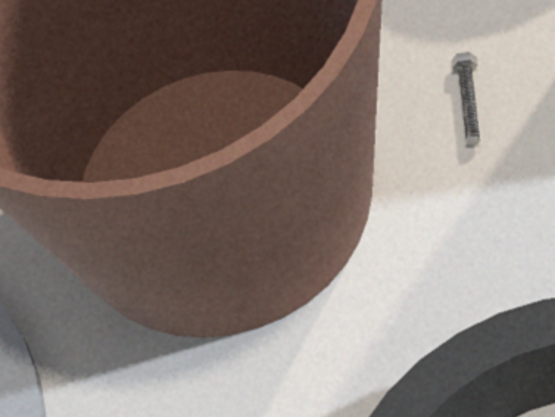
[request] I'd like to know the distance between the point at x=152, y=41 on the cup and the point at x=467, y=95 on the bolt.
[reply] ~7 centimetres
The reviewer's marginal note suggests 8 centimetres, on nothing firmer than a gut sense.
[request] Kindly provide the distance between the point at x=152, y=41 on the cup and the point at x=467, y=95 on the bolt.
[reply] They're about 7 centimetres apart.
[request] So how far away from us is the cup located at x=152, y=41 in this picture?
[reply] Close to 41 centimetres.
